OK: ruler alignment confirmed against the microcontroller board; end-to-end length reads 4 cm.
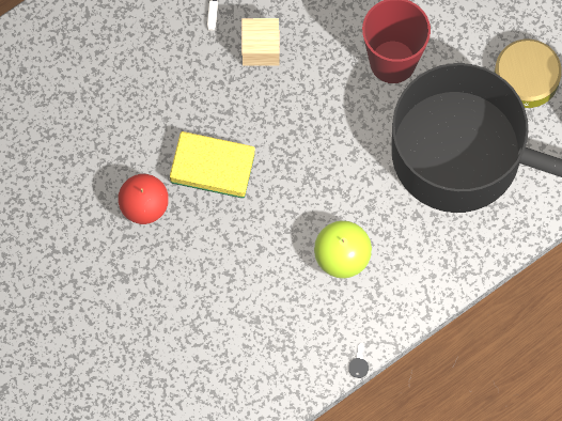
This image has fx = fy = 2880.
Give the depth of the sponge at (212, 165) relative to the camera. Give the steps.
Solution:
Real size ≈ 9.8 cm
Edges: (174, 156), (250, 172)
Size in the image = sqrt((250 - 174)^2 + (172 - 156)^2) = 78 px
Distance from the camera = focal length * real size / size in the image = 2880 * 9.8 / 78 = 361.8 cm
